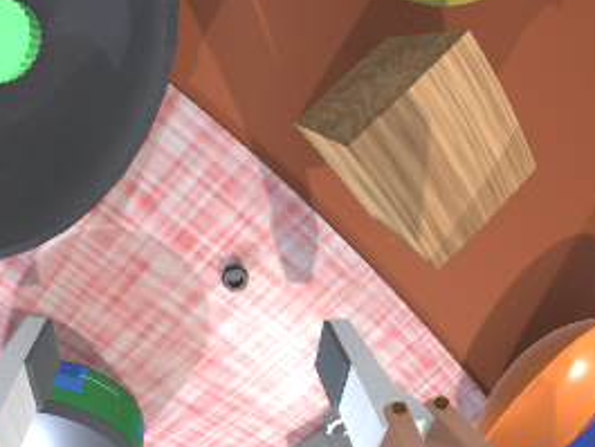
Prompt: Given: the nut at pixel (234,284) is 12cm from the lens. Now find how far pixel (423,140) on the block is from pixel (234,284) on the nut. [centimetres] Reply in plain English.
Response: I get 7 cm.

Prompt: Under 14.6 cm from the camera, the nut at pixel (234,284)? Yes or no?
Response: Yes.

